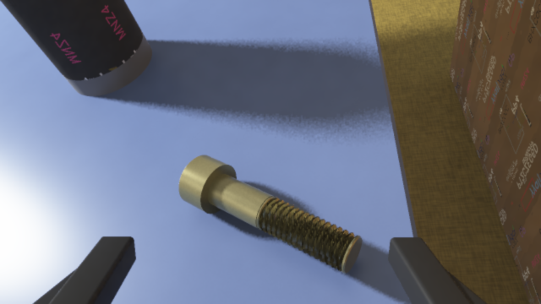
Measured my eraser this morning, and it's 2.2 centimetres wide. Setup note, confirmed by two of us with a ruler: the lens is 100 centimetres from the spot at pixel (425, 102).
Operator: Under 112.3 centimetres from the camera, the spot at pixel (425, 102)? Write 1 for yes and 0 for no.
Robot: 1
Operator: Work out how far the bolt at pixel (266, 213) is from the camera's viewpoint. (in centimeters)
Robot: ~12.7 centimetres
